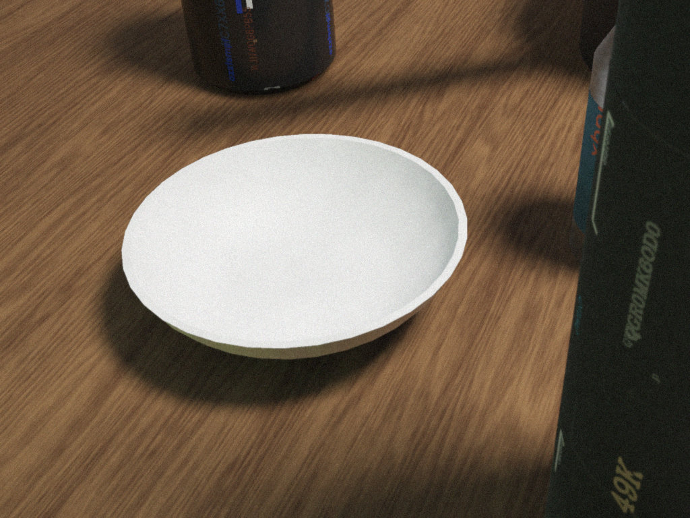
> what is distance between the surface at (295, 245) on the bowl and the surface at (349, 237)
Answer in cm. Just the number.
2.2
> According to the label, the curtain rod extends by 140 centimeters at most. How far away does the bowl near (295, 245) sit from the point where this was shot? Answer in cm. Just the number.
36.1
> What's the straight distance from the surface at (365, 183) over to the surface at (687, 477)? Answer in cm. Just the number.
21.7
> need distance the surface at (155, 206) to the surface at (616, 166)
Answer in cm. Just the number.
22.5
